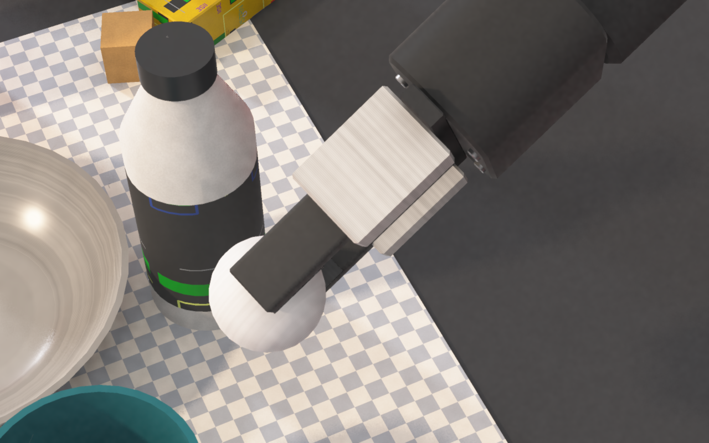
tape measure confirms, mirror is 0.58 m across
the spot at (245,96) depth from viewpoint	0.71 m.
